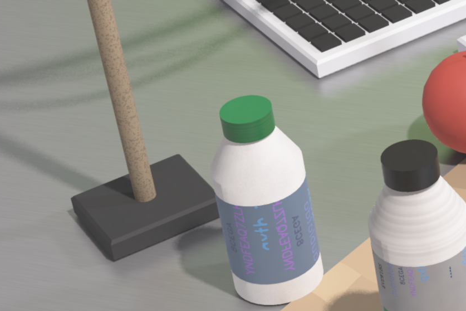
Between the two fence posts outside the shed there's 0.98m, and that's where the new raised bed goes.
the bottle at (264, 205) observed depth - 1.15m
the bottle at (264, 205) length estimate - 0.12m
